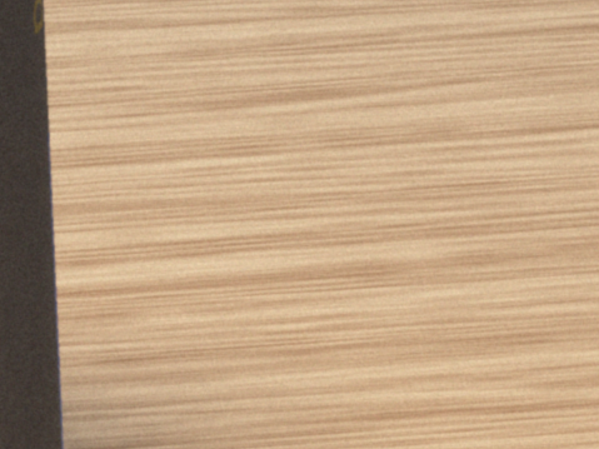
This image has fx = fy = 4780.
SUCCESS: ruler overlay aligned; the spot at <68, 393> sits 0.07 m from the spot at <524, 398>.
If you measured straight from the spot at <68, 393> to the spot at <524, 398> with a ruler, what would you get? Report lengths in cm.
7 centimeters.

